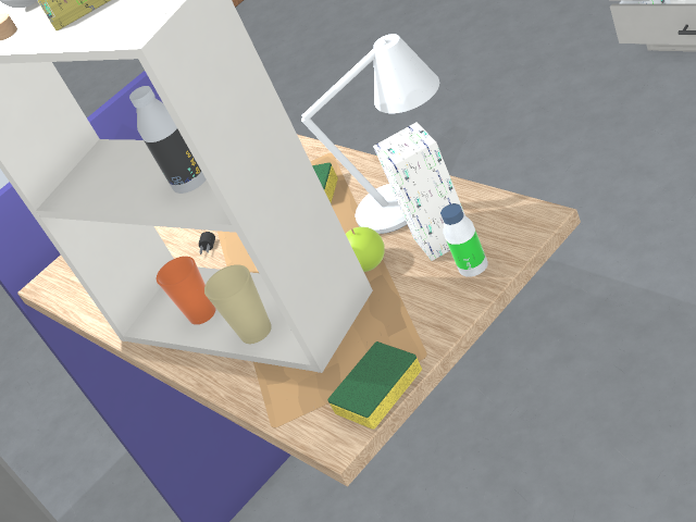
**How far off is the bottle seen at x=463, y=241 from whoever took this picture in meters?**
1.62

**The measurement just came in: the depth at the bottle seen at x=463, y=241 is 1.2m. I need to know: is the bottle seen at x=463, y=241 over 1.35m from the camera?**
No

